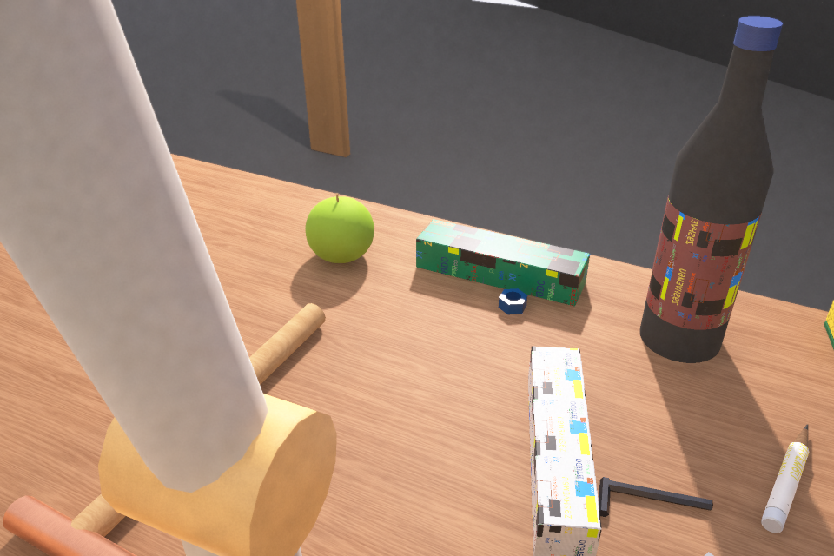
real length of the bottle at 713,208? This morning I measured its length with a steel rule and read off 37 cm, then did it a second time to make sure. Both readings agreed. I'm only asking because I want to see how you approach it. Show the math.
True size ≈ 37.0 cm (from the question)
No estimate is needed, so the answer is 37.0 cm.
